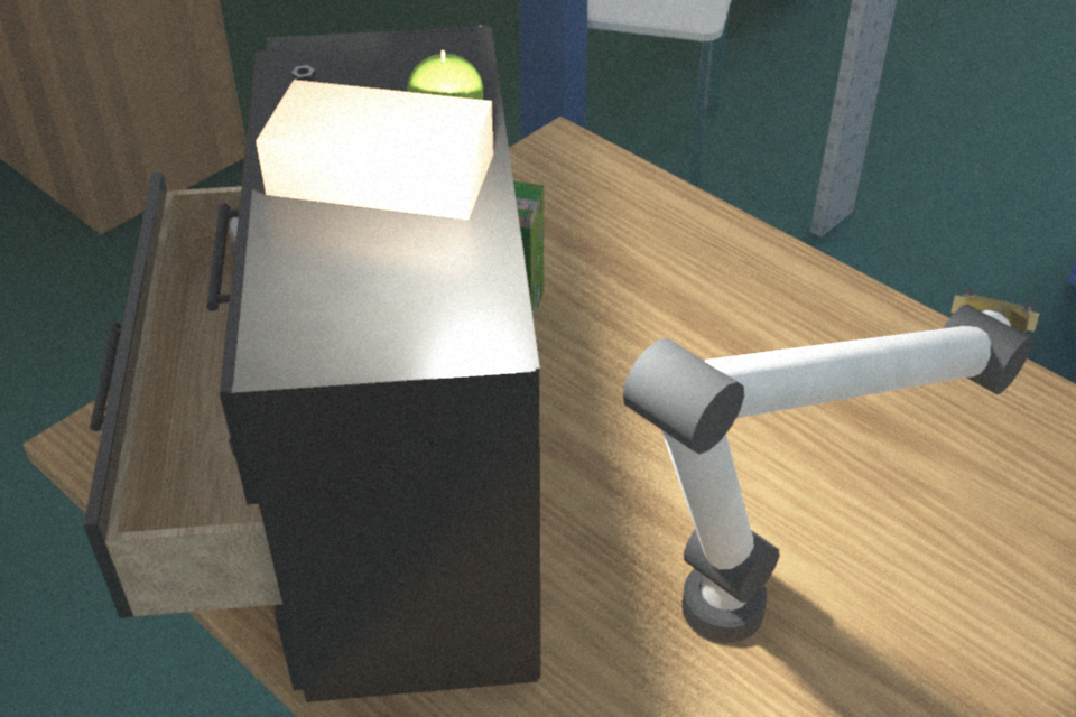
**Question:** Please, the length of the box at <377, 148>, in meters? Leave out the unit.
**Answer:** 0.197

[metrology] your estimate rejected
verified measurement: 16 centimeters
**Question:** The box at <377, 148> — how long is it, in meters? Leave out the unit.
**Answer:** 0.16

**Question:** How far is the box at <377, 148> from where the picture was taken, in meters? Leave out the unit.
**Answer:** 0.878

